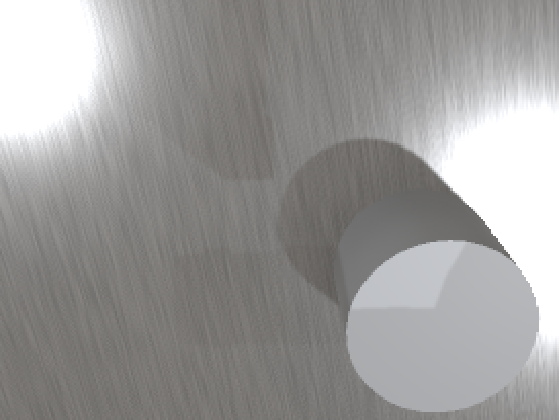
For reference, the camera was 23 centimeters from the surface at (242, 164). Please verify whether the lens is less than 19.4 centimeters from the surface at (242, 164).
Nope
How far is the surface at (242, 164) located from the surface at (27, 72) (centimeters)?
Straight line: 6.4 centimeters.
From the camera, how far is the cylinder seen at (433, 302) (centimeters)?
Depth: 19.9 centimeters.
